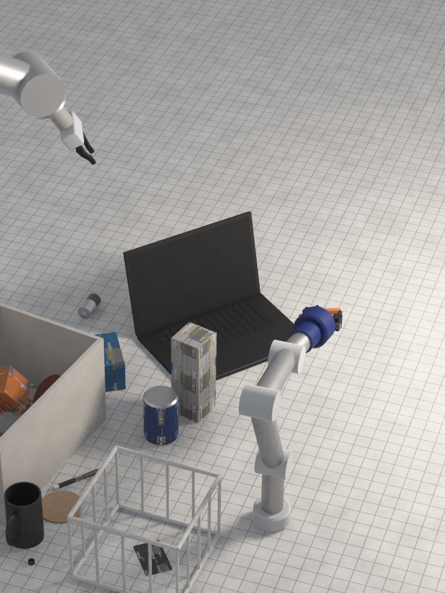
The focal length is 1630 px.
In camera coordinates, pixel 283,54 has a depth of 4.9 meters.
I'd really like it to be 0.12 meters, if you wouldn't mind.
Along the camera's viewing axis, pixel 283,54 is 4.9 meters out.
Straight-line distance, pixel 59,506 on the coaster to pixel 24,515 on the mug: 0.15 meters.
